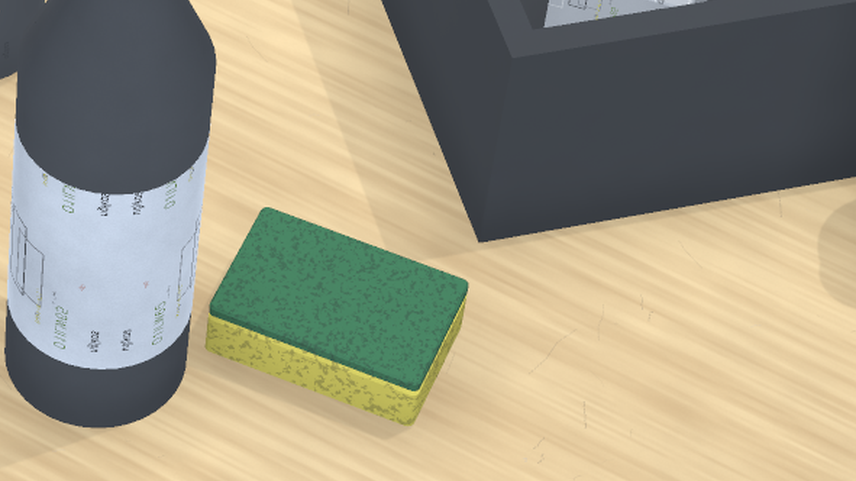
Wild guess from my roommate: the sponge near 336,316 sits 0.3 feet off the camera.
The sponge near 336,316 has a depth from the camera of 5.5 feet.
